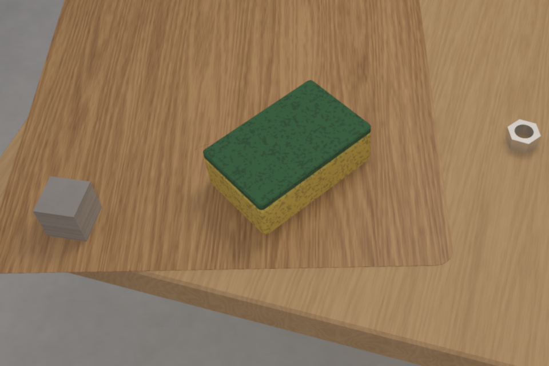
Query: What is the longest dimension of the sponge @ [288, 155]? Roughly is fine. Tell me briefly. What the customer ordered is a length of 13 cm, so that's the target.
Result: Roughly 10 cm.
